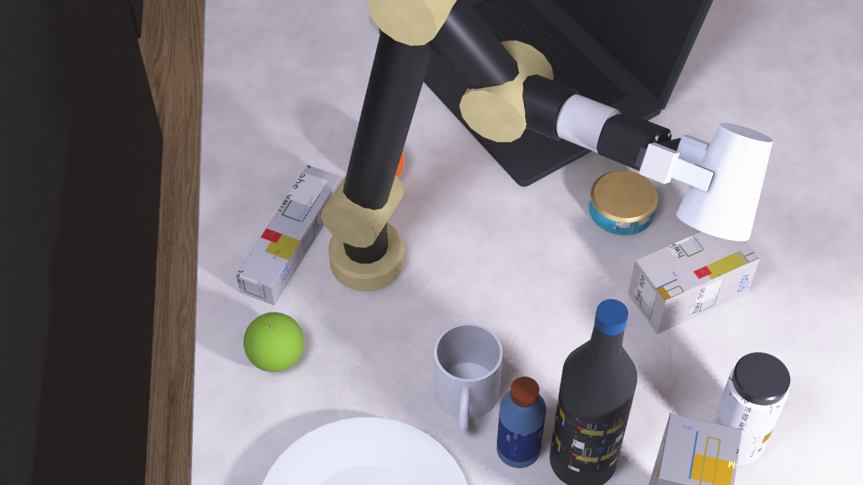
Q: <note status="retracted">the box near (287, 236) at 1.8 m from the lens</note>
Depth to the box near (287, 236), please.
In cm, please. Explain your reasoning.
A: Physical size: about 5.8 cm
Opposite edges: (270, 222), (310, 246)
Size in the image = sqrt((310 - 270)^2 + (246 - 222)^2) = 47 px
Focal length: about 1300 px
Depth = focal length * physical size / size in the image = 1300 * 5.8 / 47 = 160.4 cm
